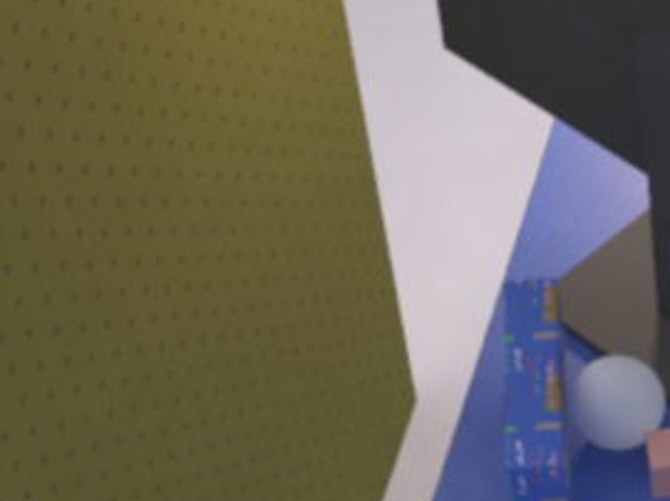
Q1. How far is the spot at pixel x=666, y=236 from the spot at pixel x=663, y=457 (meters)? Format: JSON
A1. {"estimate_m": 0.16}

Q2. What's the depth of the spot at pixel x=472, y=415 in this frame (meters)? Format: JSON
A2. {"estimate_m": 1.76}

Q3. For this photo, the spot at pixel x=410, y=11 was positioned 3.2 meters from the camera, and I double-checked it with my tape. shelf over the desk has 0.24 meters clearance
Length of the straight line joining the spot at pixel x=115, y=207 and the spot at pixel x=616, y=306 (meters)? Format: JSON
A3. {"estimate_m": 0.38}

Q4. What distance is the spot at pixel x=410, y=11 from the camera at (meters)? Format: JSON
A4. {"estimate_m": 3.2}

